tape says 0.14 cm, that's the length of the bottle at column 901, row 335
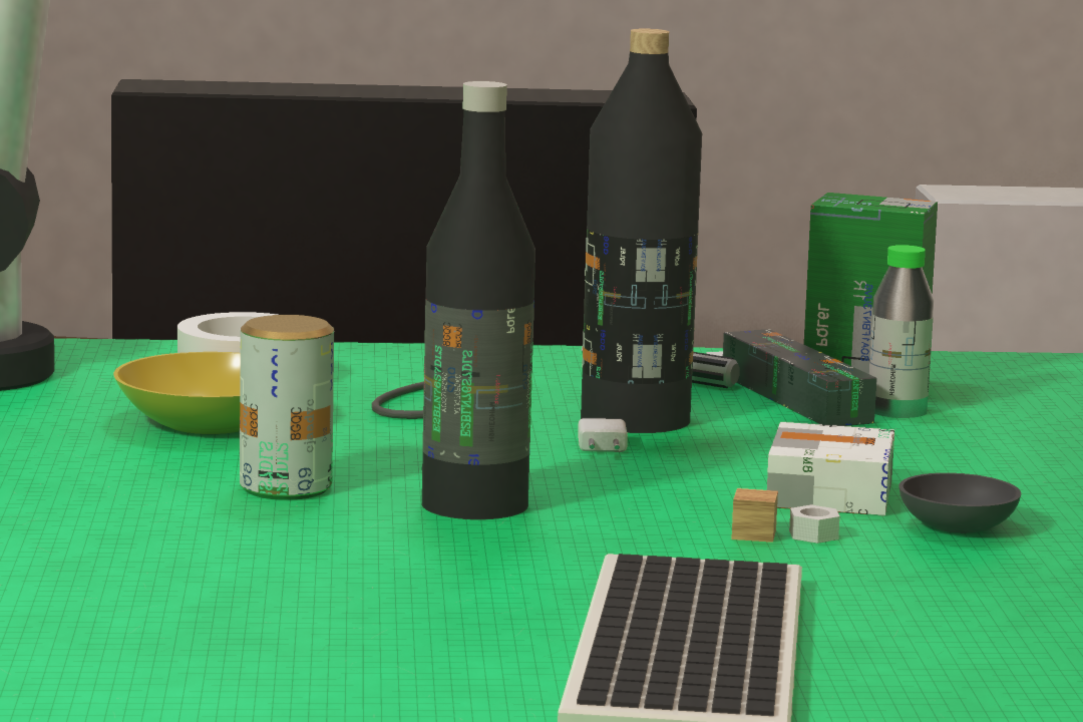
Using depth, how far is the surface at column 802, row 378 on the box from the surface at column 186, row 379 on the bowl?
0.49 meters

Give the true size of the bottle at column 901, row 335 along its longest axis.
Roughly 0.14 meters. The 0.14 cm figure must have the wrong number or unit.

